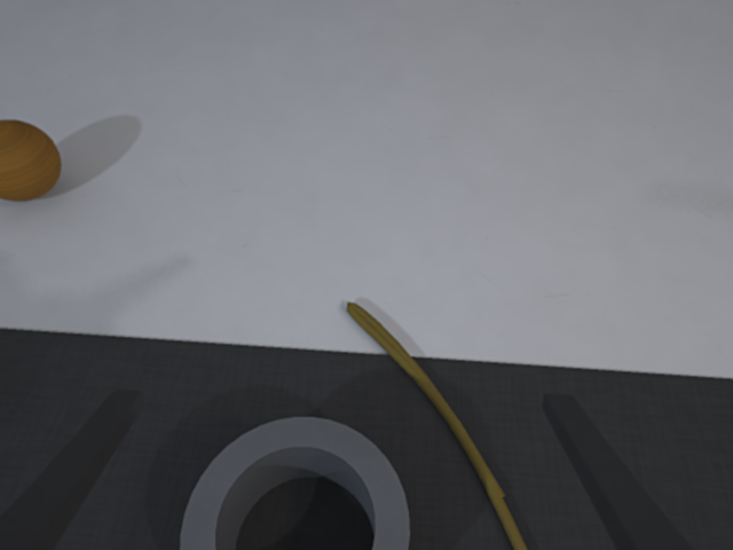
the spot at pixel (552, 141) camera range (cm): 51.8
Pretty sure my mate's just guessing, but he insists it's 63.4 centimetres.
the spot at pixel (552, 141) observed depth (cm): 51.8
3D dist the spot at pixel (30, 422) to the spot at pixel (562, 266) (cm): 38.2
